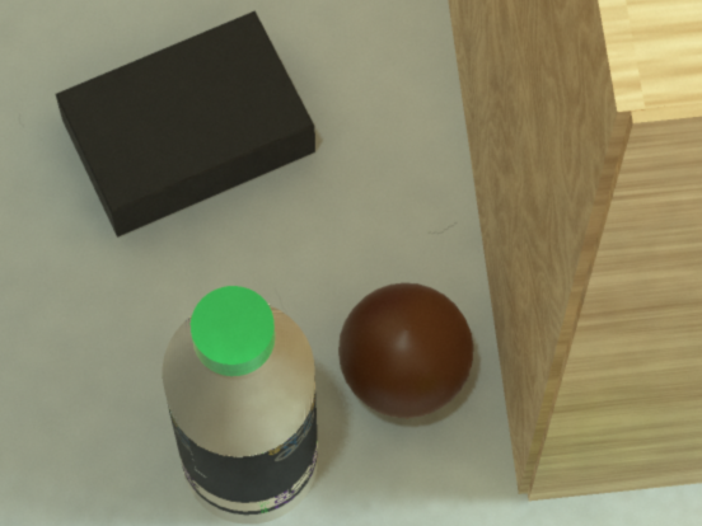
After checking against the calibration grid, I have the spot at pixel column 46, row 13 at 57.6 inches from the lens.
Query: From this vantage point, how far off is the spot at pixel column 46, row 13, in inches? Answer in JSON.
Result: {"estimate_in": 57.6}
